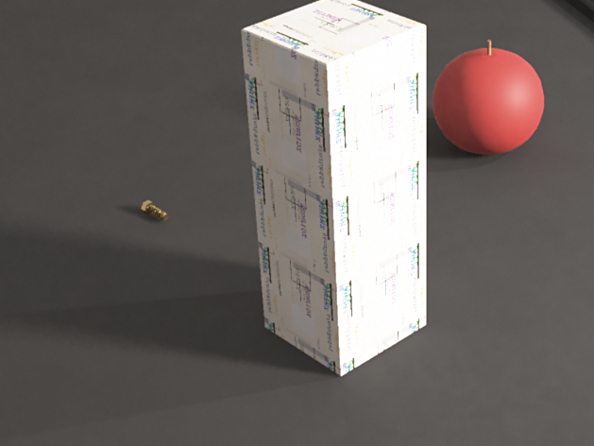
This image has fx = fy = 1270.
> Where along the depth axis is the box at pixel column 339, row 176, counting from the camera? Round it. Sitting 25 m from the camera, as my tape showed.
I think there's been a mix-up: it looks like 25 in, not 25 m.
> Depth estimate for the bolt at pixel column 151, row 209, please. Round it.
Somewhere near 33 in.
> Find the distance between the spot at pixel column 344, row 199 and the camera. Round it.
25 in or so.
